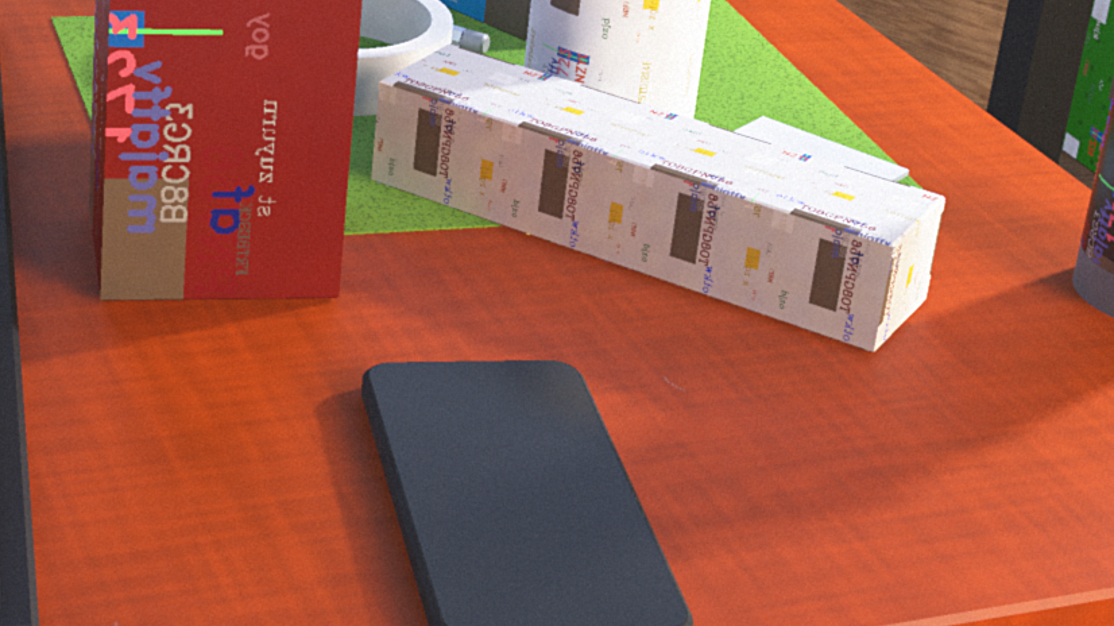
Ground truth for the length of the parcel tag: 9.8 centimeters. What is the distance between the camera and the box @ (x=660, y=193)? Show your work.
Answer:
Actual size ≈ 19.9 cm
Edges: (378, 110), (928, 280)
Size in the image = √((928 - 378)² + (280 - 110)²) = 576 px
Focal length ≈ 2420 px
Distance from the camera = focal length × actual size / size in the image = 2420 × 19.9 / 576 = 83.6 cm
